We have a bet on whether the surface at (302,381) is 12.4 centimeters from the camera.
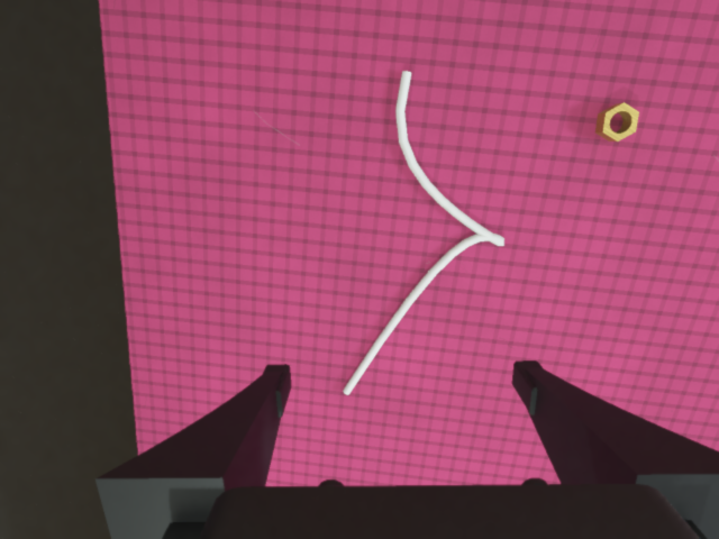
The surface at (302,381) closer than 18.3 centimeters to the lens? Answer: nope
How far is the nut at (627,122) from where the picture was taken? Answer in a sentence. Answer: That's 24.9 centimeters.
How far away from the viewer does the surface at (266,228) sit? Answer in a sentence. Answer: Its depth is about 29 centimeters.
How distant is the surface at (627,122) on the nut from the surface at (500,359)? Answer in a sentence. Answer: They're about 17.9 centimeters apart.
